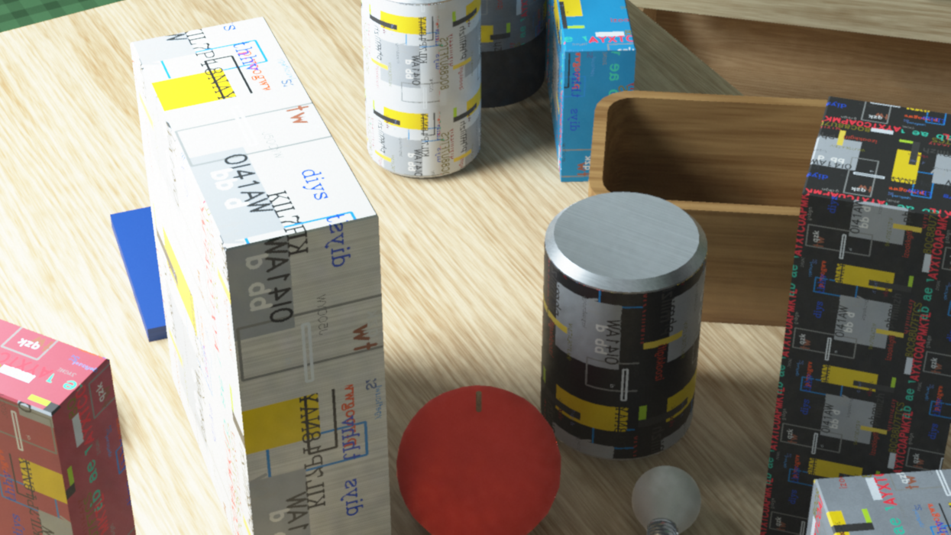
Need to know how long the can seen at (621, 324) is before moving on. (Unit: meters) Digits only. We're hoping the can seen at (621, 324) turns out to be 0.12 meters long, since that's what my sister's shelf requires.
0.126

